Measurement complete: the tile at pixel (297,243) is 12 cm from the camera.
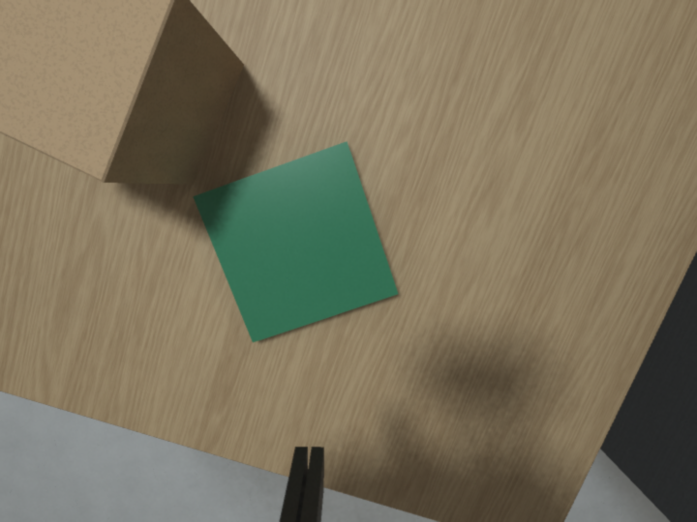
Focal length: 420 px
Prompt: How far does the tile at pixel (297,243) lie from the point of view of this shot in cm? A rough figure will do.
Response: 12

